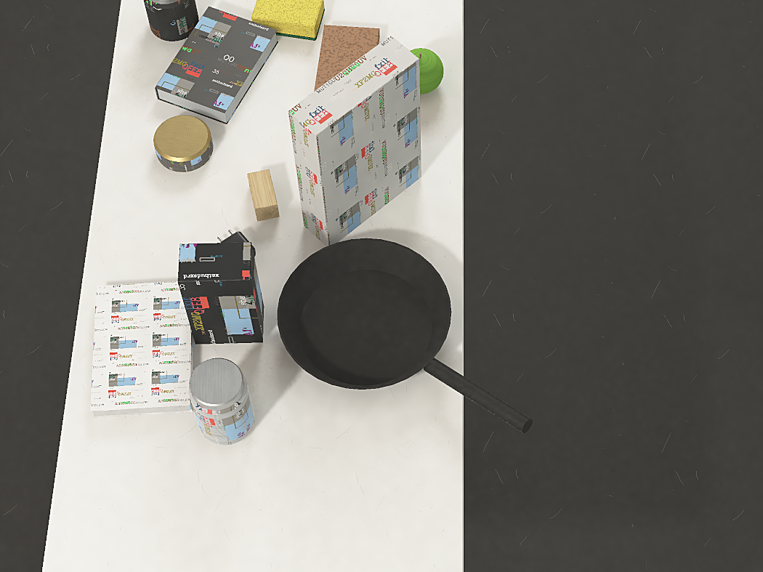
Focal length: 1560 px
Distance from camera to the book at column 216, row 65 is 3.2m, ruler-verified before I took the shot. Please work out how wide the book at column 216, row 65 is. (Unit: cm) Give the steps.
Depth ≈ 320.0 cm (as stated)
Endpoints: (183, 43), (250, 85)
Span in the image = √((250 - 183)² + (85 - 43)²) = 79 px
Physical span = depth · span in the image / focal length = 320.0 · 79 / 1560 = 16.2 cm
